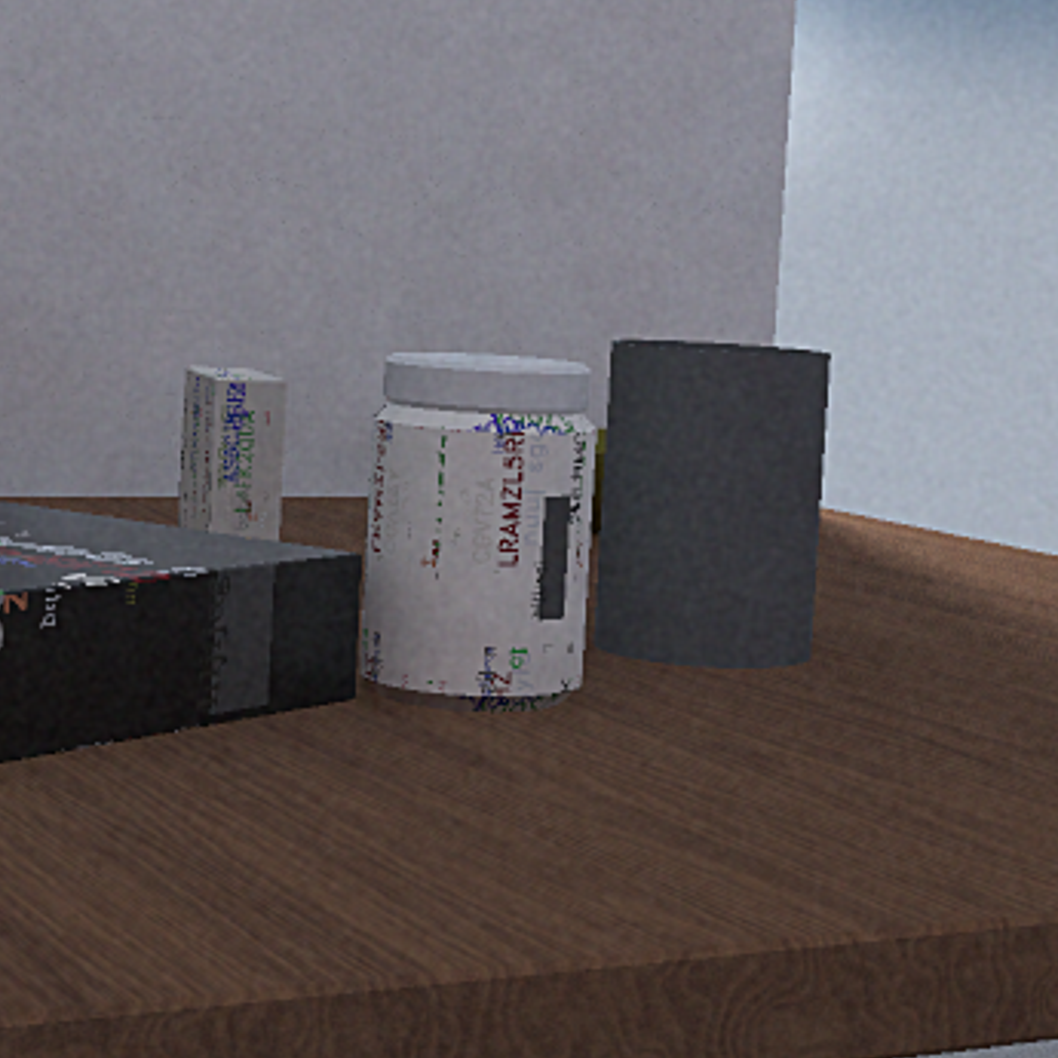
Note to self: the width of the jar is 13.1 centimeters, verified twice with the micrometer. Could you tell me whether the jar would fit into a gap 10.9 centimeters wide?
no

